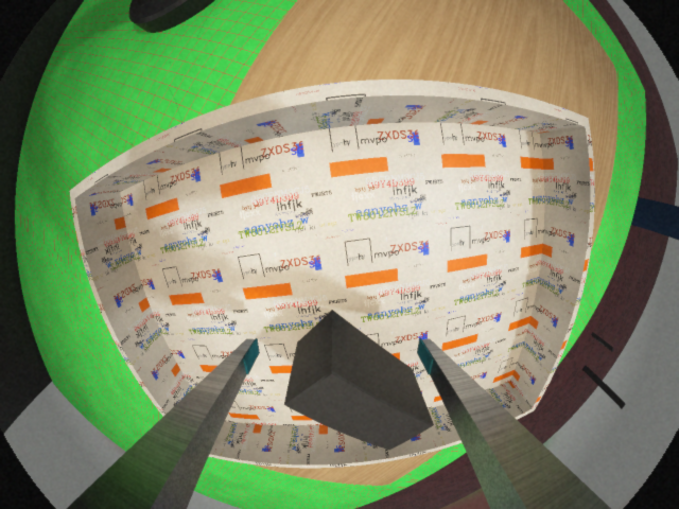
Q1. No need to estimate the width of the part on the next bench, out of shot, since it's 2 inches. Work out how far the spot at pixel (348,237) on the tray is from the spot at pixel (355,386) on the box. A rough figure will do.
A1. approx. 3 inches

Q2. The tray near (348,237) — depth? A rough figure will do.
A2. approx. 5 inches

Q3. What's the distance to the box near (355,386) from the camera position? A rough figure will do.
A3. approx. 3 inches

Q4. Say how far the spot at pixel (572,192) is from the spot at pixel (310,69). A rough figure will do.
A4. approx. 7 inches

